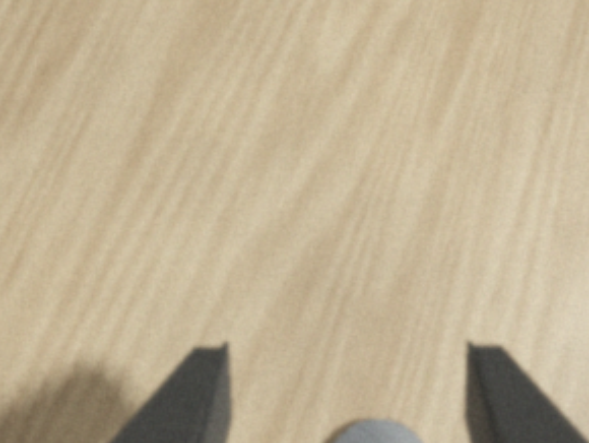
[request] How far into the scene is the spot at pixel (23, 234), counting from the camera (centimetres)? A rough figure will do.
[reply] I'd estimate 15 cm.
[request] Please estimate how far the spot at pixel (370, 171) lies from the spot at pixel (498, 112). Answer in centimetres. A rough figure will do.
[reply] 3 cm
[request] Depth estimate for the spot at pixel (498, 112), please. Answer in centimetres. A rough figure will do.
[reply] 17 cm or so.
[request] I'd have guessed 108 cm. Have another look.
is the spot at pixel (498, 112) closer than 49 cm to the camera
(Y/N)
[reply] Y.
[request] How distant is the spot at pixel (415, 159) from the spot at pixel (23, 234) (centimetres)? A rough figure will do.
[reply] My estimate is 7 cm.
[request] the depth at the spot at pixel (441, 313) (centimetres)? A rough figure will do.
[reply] Around 16 cm.
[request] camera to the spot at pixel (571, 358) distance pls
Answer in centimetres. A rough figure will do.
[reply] Looks like 16 cm.
